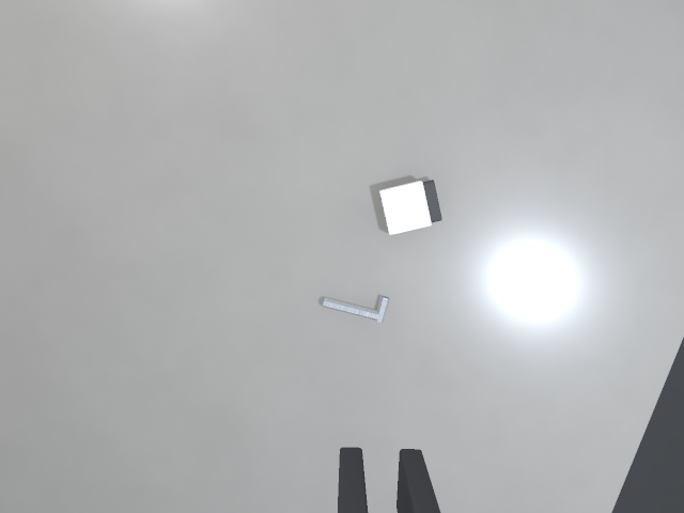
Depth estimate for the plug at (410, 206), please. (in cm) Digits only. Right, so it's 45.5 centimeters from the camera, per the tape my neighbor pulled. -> 45.5
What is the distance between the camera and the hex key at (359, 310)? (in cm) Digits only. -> 47.7
